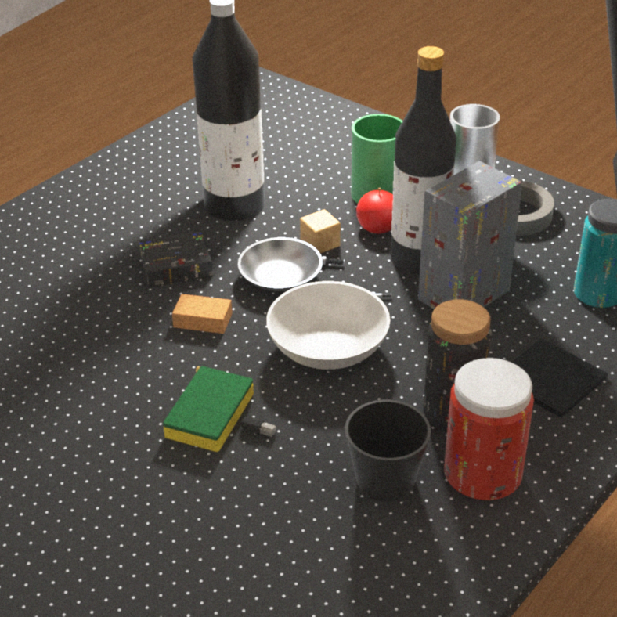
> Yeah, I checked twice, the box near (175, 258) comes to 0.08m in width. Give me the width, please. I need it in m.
0.08m.
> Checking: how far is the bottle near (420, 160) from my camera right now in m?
Approx. 1.31m.
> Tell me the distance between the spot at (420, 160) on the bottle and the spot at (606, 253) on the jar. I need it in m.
Approx. 0.23m.
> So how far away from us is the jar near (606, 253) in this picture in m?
Approx. 1.29m.
